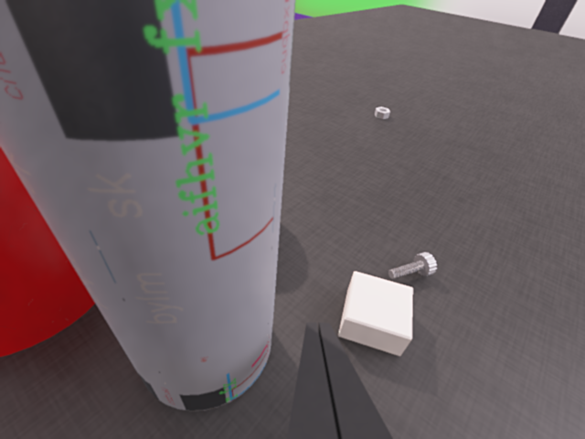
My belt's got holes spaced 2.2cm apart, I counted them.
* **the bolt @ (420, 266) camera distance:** 16.6cm
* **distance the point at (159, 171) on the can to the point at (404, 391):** 12.8cm
